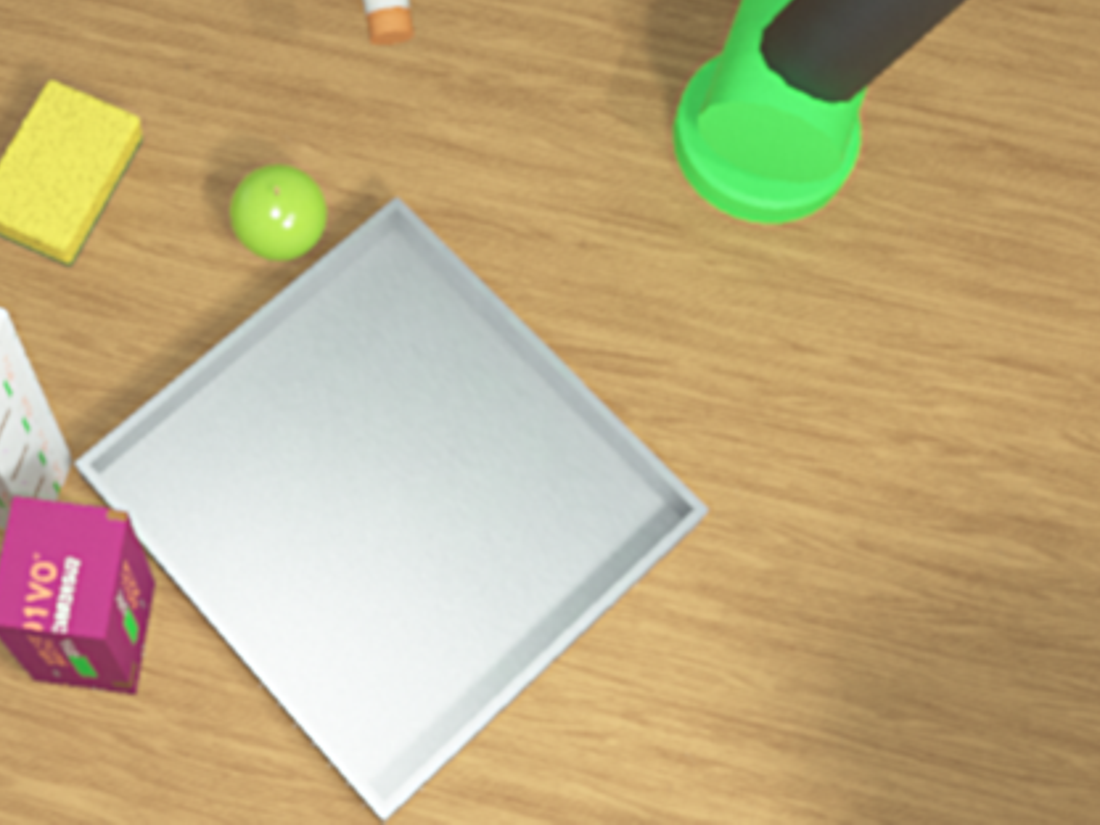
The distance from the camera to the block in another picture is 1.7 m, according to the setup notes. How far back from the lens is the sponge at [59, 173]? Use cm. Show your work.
Real size ≈ 11.7 cm
Edges: (19, 243), (98, 102)
Size in the image = sqrt((98 - 19)^2 + (243 - 102)^2) = 162 px
Focal length ≈ 1920 px
Depth = focal length * real size / size in the image = 1920 * 11.7 / 162 = 138.7 cm
